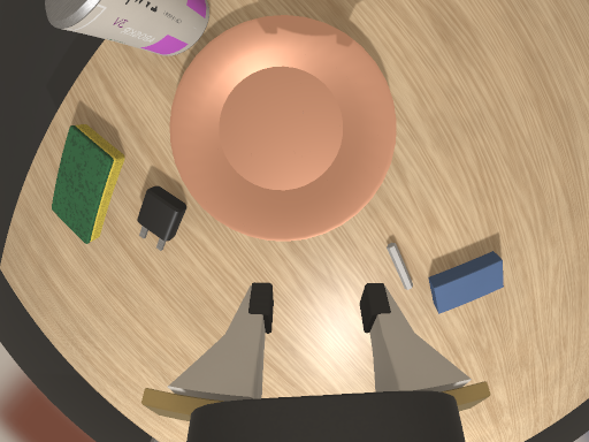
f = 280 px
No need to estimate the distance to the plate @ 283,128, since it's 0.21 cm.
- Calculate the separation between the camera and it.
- Roughly 0.208 m. The 0.21 cm figure must have the wrong number or unit.
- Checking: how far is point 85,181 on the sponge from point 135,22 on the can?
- about 0.171 m
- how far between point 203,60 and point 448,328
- about 0.34 m
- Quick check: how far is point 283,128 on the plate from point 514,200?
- about 0.216 m
